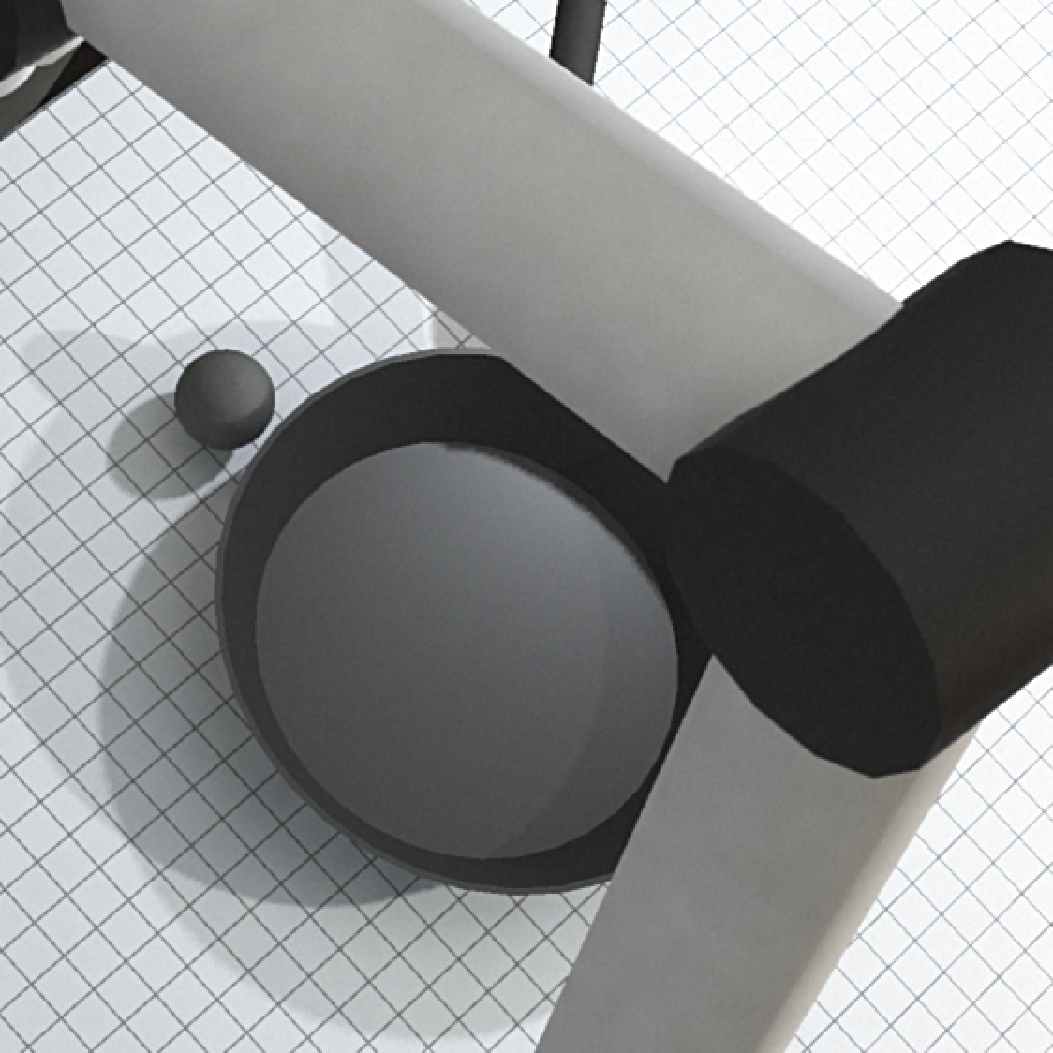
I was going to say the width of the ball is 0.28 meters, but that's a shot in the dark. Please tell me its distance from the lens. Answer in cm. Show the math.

True size ≈ 4.2 cm
Edge pixels: (188, 363), (260, 435)
Size in the image = √((260 − 188)² + (435 − 363)²) = 102 px
Focal length ≈ 3690 px
Distance from the camera = focal length × true size ÷ size in the image = 3690 × 4.2 ÷ 102 = 151.9 cm
